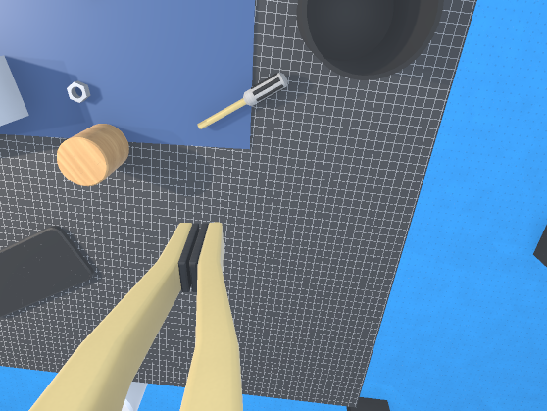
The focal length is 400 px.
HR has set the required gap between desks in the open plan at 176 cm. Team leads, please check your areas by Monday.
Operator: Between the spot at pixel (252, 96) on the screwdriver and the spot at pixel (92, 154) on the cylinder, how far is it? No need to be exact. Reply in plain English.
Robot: Around 14 cm, point to point.
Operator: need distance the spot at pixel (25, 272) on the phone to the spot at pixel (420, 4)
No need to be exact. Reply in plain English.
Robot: Roughly 46 cm in a straight line.
